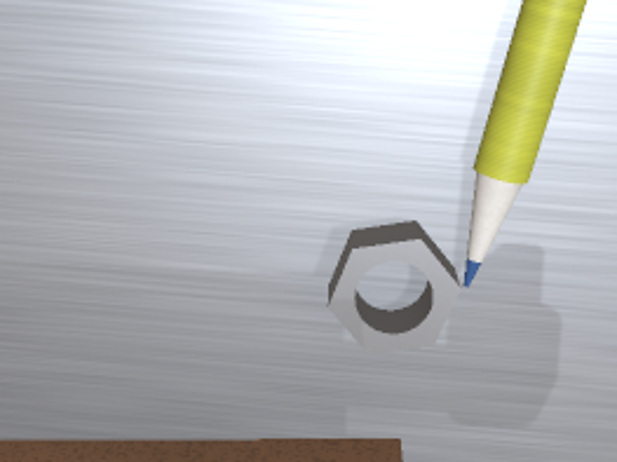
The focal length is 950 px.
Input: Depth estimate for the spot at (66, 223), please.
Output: 167 mm
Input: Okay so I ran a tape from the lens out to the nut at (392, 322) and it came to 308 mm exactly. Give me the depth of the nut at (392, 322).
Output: 308 mm
